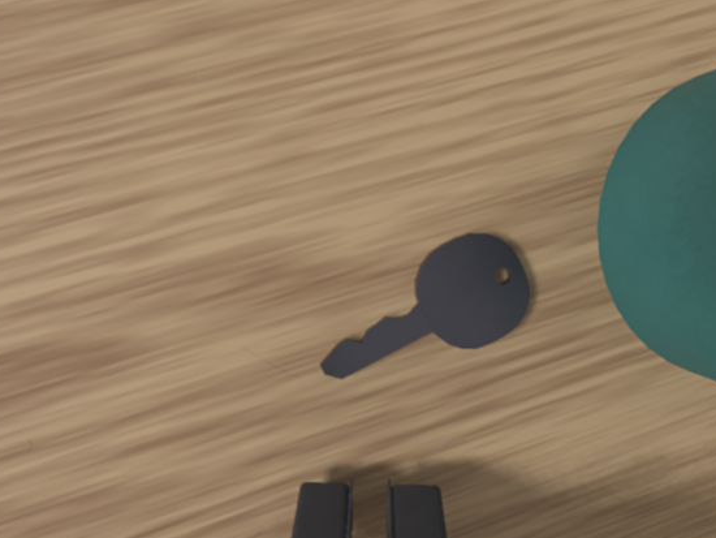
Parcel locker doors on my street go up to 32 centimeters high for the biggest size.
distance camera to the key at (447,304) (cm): 12.6
